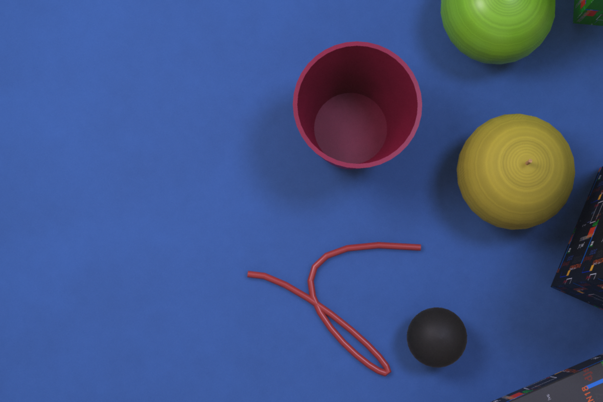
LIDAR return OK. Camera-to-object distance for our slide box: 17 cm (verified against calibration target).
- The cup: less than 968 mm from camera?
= Yep.
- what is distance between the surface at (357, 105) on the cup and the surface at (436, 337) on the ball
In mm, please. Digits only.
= 184
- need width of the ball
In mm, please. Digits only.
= 42
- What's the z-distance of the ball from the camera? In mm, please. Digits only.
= 740
